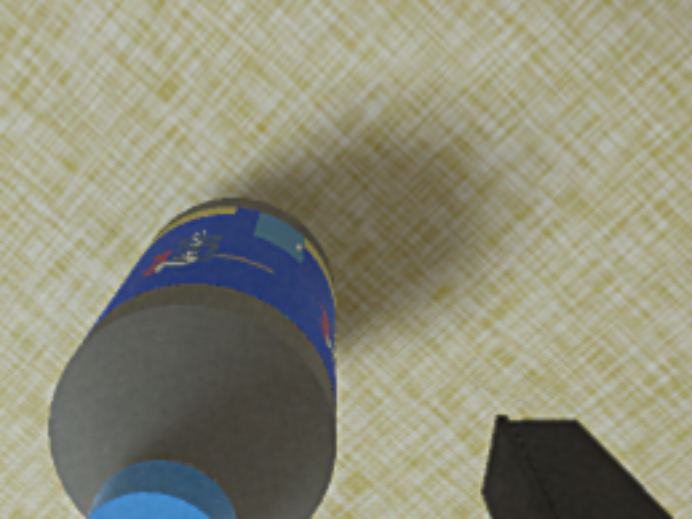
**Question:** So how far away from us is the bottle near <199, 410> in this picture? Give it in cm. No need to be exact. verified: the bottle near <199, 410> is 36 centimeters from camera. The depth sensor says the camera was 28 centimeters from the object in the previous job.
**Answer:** 36 centimeters.

